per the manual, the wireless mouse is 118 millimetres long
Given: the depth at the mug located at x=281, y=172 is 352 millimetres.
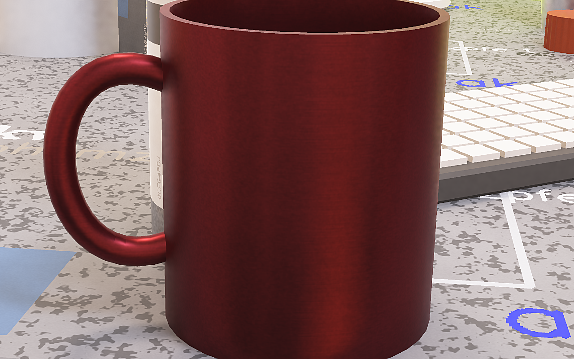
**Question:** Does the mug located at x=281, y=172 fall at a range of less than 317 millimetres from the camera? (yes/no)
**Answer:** no

